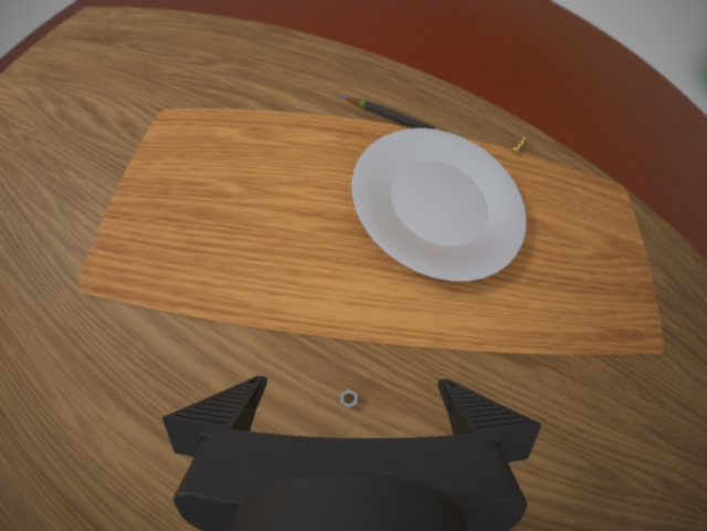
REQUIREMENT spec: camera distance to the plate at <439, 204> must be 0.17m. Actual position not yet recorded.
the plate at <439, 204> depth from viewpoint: 0.336m
